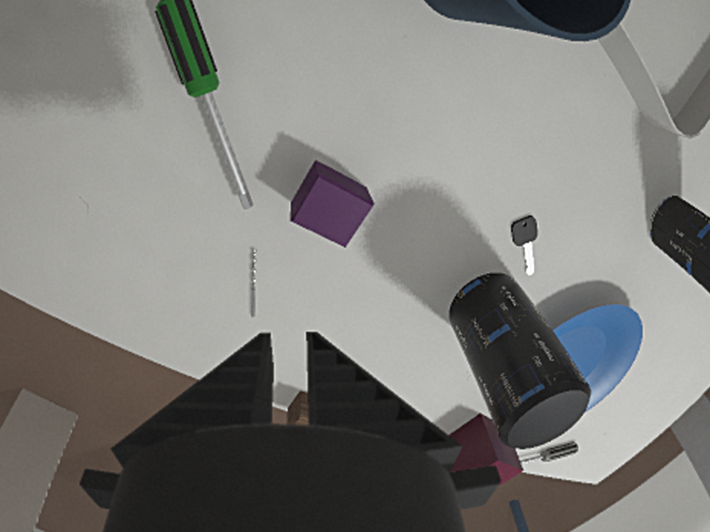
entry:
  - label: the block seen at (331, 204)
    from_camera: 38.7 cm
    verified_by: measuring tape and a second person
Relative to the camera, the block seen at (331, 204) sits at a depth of 38.7 cm.
